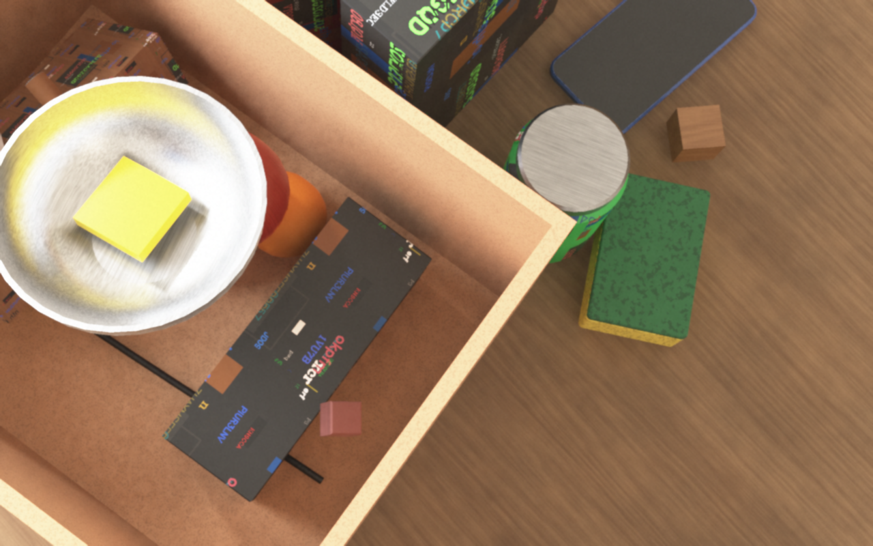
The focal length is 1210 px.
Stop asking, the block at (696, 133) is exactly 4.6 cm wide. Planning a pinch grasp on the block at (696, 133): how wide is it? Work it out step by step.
Real size: about 4.6 cm (your figure)
So the width is 4.6 cm.
